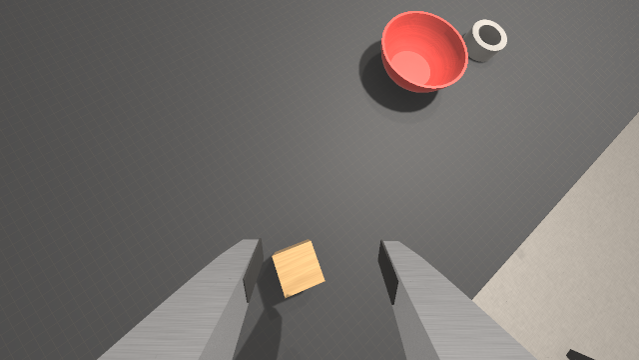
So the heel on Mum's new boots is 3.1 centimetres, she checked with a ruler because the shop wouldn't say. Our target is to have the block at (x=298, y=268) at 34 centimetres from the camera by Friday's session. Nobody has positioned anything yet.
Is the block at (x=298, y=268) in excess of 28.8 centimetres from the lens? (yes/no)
No

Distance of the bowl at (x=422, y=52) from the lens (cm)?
28.3 centimetres

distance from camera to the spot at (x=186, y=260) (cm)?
20.6 centimetres

